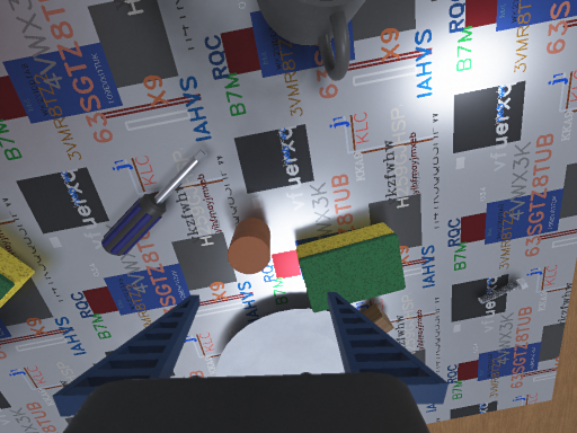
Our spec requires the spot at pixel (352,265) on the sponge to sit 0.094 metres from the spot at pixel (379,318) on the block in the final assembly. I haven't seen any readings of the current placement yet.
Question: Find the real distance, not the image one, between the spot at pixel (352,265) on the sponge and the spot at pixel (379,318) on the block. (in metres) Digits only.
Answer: 0.087

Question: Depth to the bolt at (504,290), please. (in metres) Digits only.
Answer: 0.332

